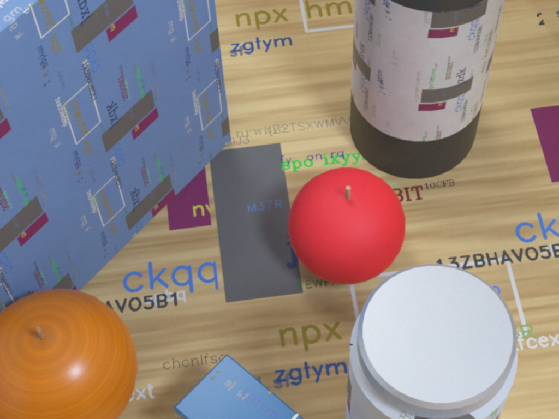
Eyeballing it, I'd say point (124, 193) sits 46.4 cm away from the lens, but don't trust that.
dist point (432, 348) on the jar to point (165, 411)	18.6 cm
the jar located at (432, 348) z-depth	47.3 cm
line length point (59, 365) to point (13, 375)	2.2 cm
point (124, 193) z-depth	61.7 cm
